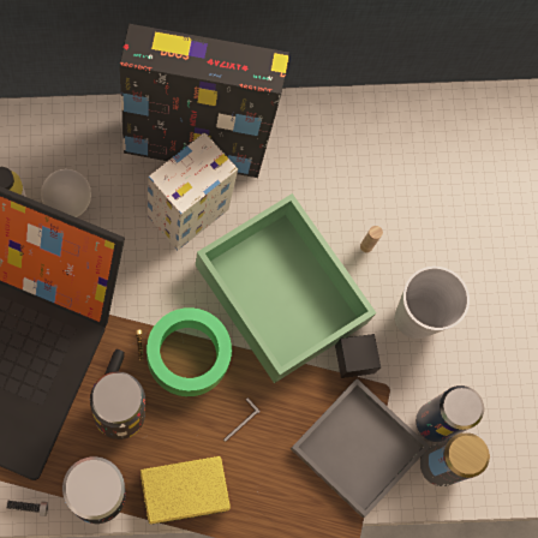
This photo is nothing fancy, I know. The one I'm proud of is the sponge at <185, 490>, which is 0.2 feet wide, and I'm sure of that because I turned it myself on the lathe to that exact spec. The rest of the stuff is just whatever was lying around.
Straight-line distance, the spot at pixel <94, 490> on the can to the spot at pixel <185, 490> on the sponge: 0.4 feet.
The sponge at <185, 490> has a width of 0.2 feet.
